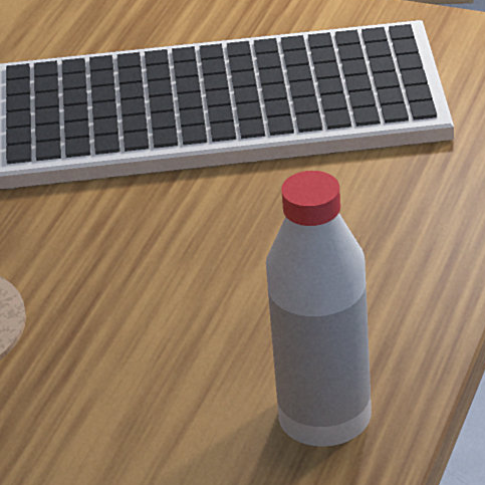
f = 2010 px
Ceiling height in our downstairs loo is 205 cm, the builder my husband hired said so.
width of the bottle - 5 cm.
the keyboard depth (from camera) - 134 cm.
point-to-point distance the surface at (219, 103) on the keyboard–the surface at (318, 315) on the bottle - 33 cm.
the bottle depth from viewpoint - 105 cm.
